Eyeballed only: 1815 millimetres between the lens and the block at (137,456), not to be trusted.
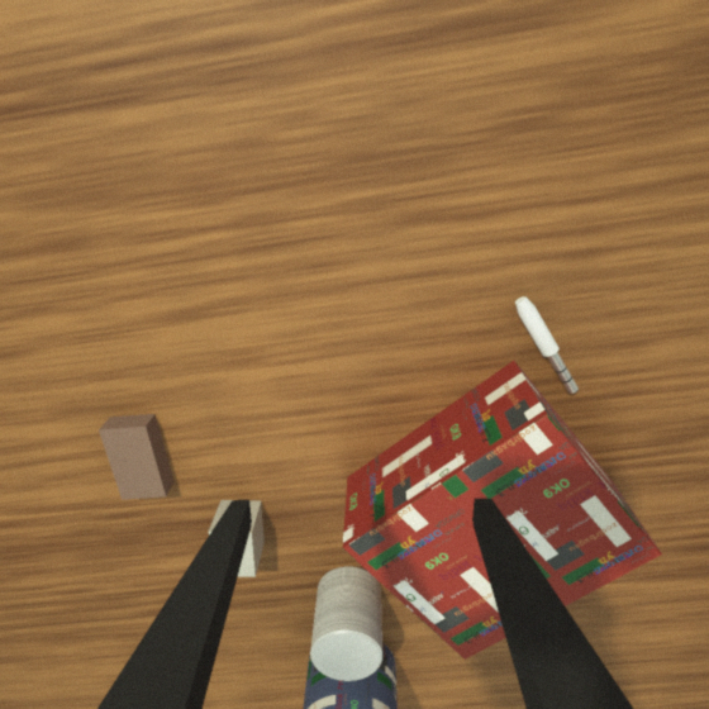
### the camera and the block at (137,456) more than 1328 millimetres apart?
No.

